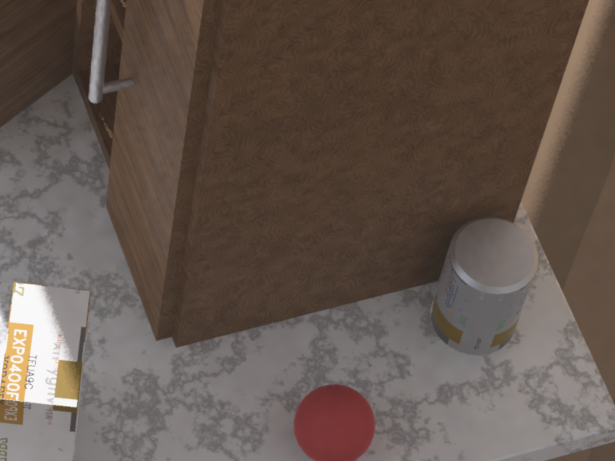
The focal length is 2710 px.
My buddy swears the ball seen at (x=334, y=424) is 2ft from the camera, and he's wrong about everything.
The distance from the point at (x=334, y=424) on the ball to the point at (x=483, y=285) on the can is 0.6ft.
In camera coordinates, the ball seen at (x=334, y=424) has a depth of 7.1ft.
